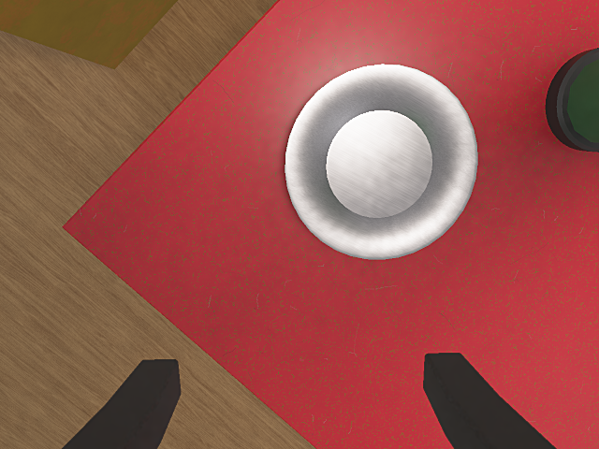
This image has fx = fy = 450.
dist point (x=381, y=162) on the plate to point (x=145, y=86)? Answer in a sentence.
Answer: I get 1026 mm.
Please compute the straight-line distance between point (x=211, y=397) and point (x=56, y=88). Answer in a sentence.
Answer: My estimate is 1036 mm.
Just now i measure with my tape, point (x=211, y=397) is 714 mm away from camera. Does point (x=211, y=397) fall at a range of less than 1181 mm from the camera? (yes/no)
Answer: Yes
